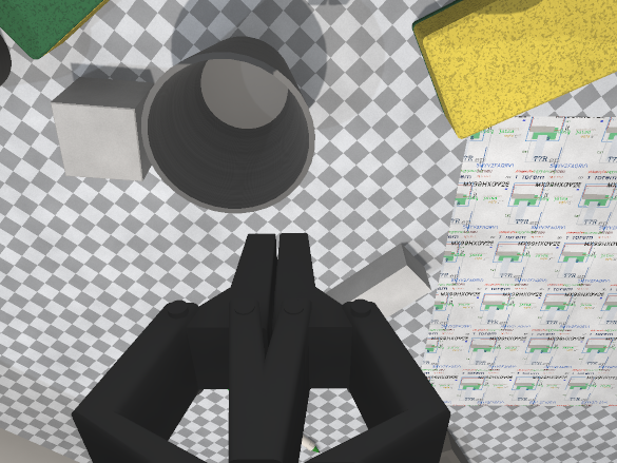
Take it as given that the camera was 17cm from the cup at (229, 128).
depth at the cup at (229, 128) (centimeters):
17
